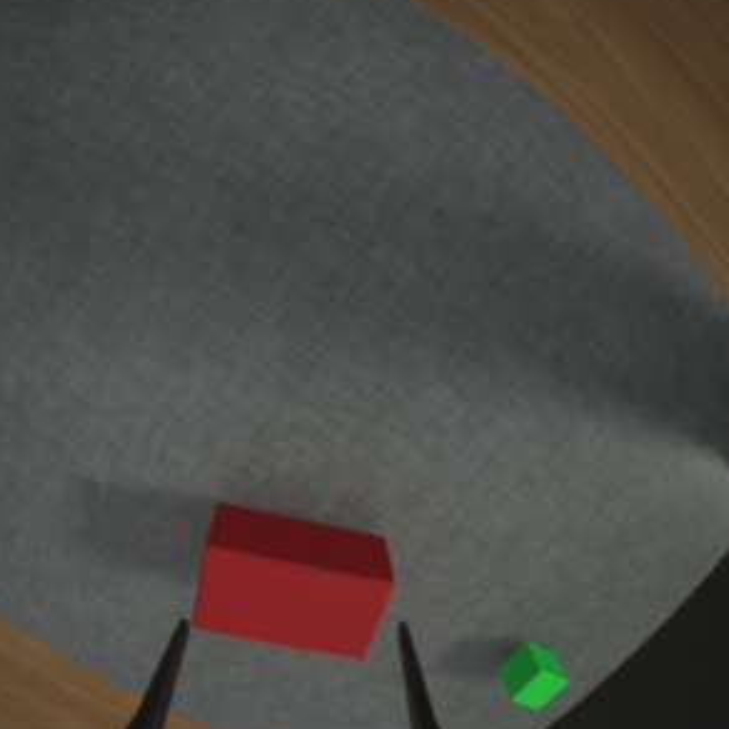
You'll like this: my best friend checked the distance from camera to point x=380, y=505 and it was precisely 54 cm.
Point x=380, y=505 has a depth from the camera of 54 cm.
